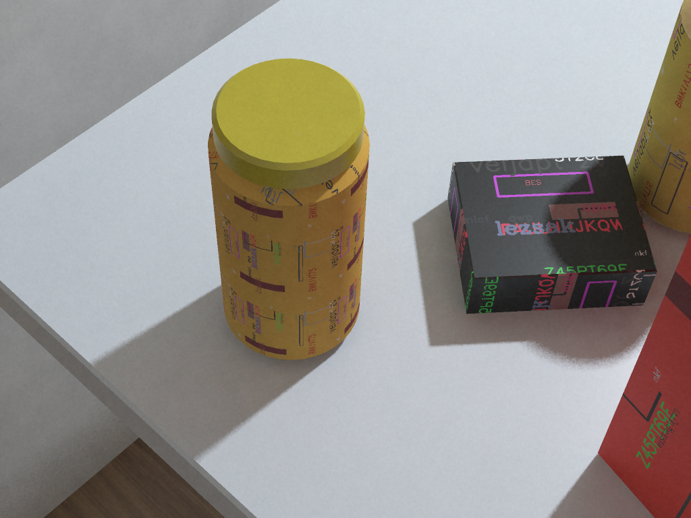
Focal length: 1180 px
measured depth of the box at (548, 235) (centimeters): 56.8
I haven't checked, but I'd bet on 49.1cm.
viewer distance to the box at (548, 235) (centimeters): 56.8
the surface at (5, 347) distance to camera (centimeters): 99.8
